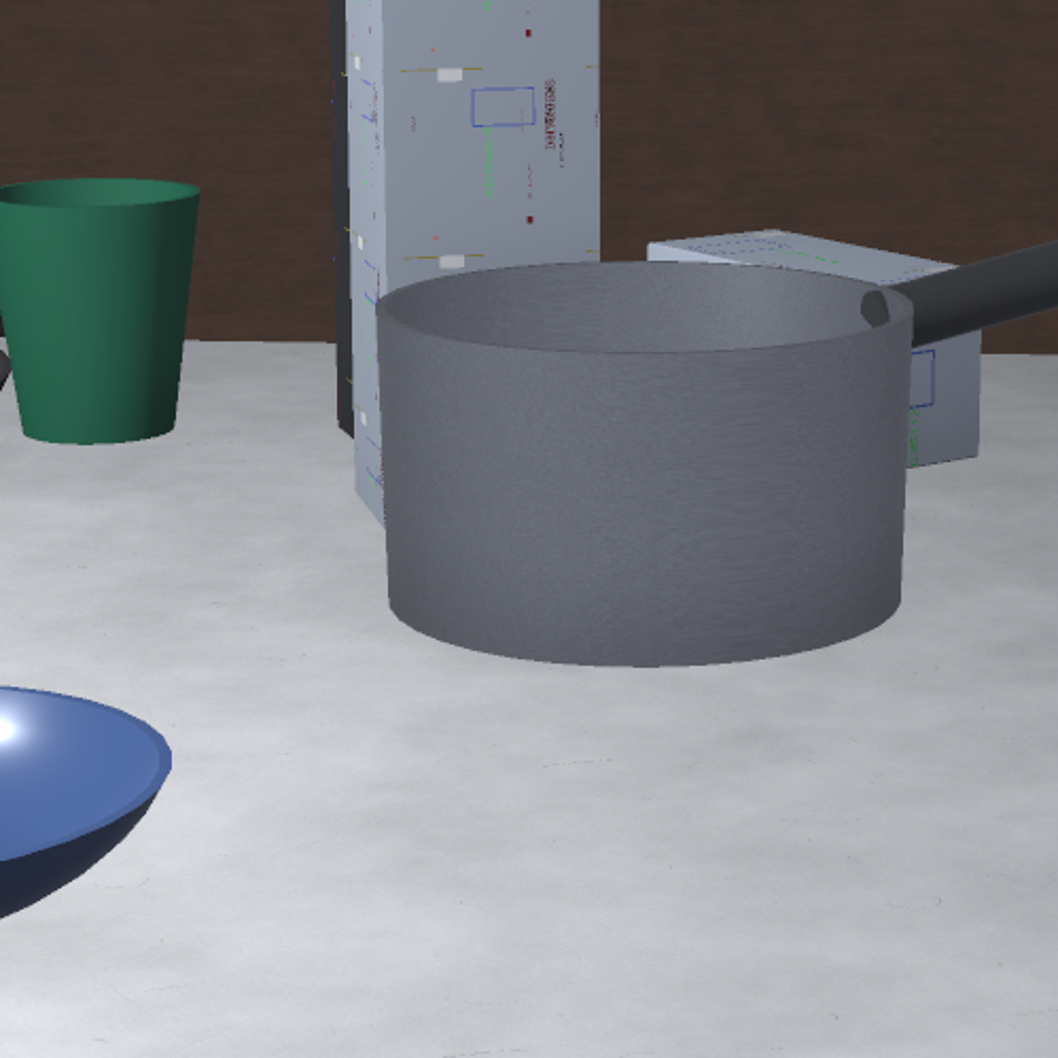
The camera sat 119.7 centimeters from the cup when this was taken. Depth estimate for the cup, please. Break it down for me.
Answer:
Depth ≈ 119.7 cm (from the question)
Answer: 119.7 cm
